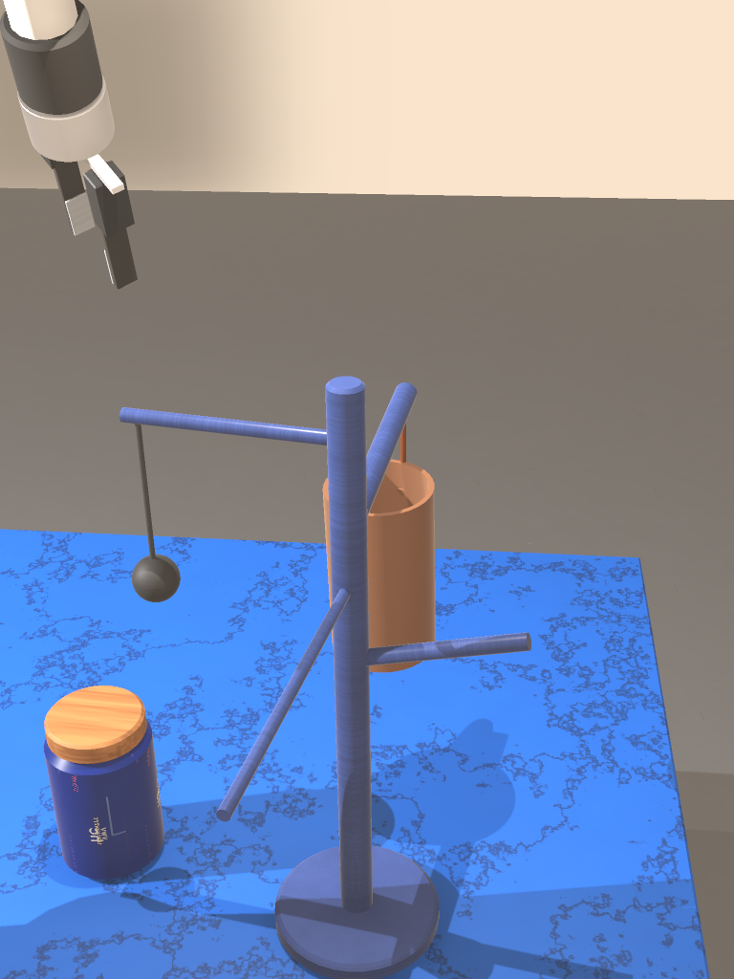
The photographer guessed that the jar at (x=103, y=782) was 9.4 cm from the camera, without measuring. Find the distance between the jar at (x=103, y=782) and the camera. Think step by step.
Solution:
Physical size ≈ 6.6 cm
Edges: (50, 791), (157, 773)
Size in pixels = sqrt((157 - 50)^2 + (791 - 773)^2) = 109 px
Focal length ≈ 1230 px
Distance = focal length * physical size / size in pixels = 1230 * 6.6 / 109 = 74.5 cm
